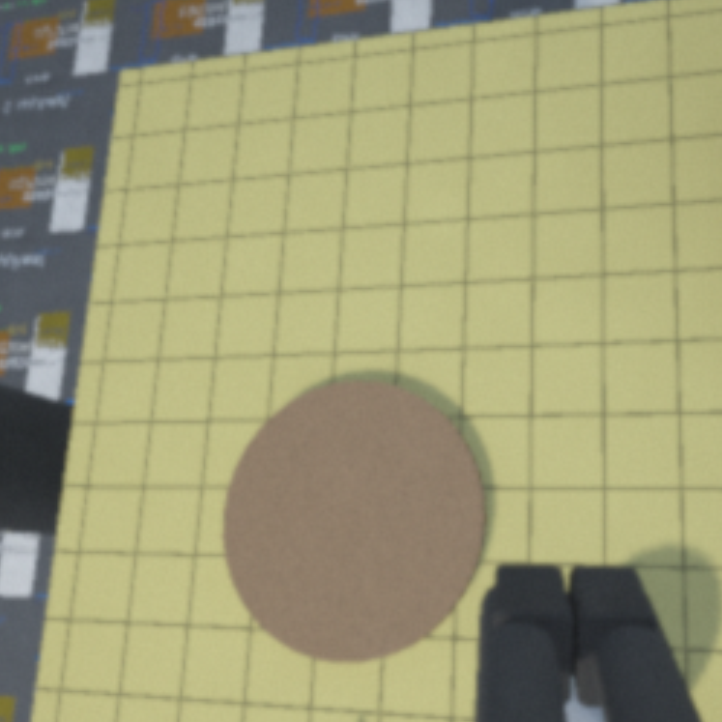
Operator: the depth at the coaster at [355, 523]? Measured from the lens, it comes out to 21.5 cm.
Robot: 21.5 cm
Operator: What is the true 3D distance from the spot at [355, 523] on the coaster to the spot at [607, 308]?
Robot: 8 cm
